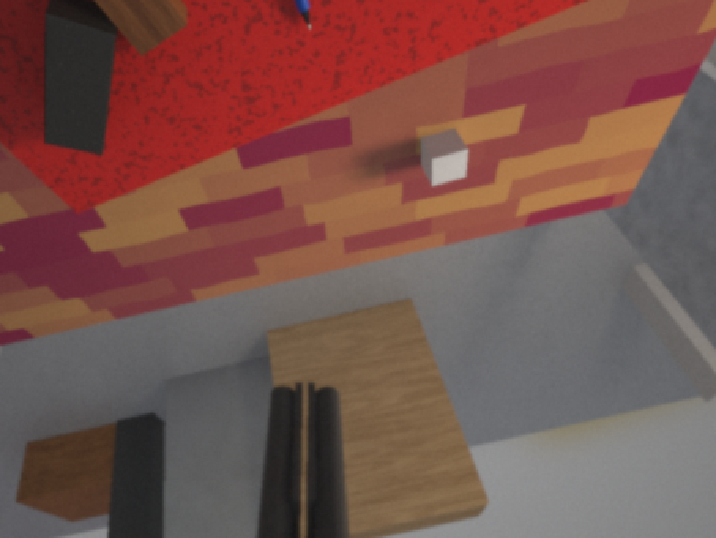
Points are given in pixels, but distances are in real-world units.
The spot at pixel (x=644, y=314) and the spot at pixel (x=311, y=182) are 2564 millimetres apart.
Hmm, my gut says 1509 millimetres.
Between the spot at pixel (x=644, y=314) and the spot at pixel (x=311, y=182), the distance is 2564 millimetres.
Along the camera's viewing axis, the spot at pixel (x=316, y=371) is 2069 millimetres out.
